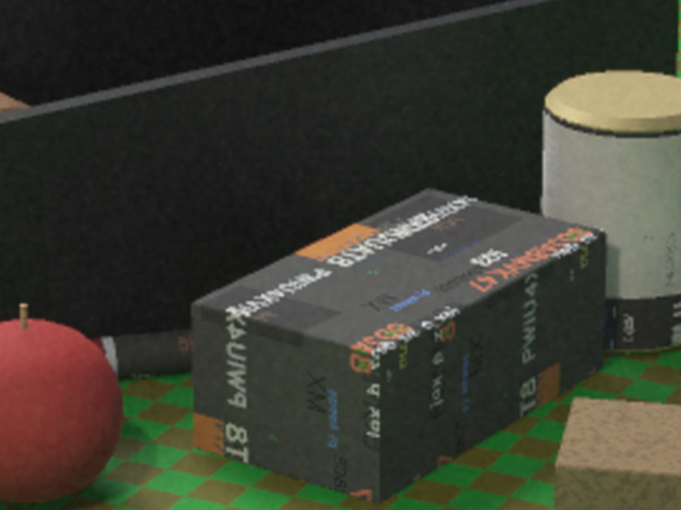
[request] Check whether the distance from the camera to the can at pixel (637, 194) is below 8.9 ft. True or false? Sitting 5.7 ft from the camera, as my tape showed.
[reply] True
